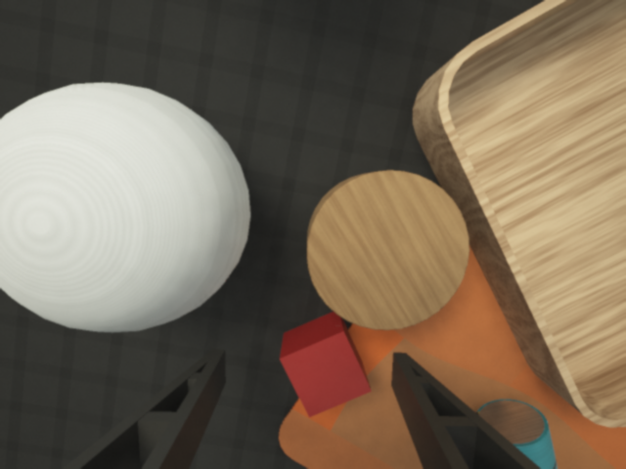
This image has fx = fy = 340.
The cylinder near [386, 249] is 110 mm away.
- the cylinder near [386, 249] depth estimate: 110 mm.
